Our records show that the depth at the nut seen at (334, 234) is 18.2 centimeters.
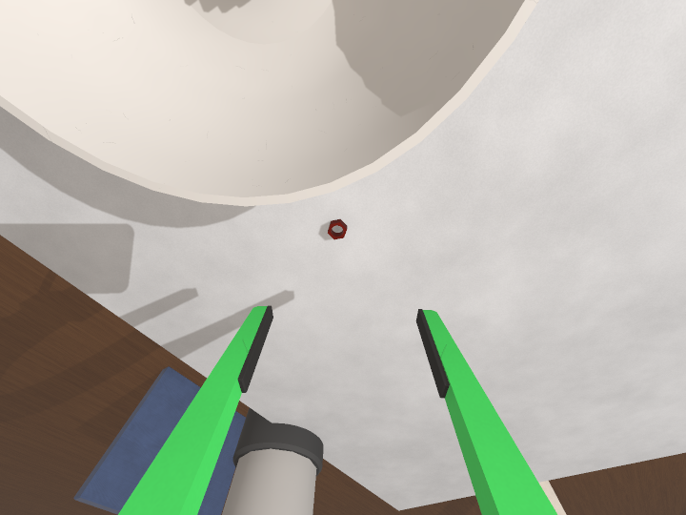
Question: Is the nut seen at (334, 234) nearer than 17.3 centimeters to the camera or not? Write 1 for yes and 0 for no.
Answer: 0

